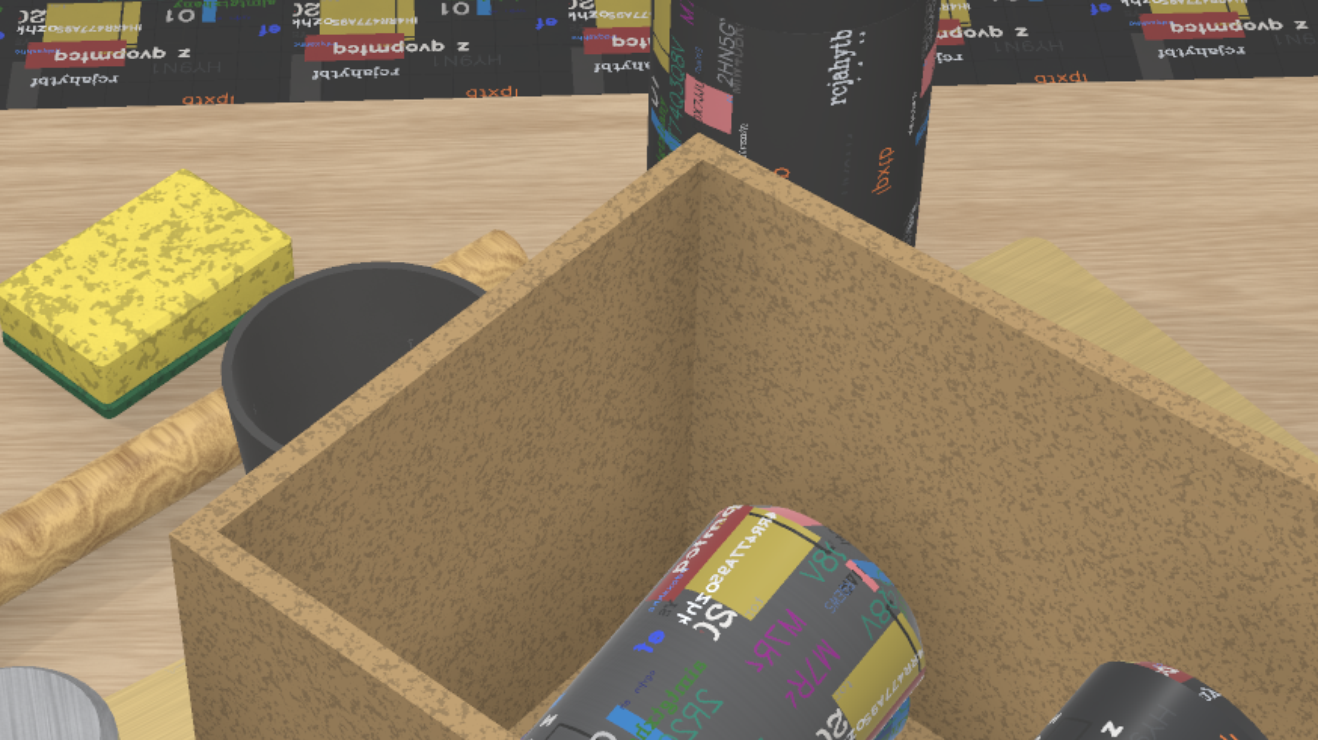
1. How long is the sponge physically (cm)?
9.1
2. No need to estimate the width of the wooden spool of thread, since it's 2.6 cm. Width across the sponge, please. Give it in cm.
6
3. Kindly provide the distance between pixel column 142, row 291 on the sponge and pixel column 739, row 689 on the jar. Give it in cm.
33.8
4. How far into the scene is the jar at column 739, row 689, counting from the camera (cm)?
74
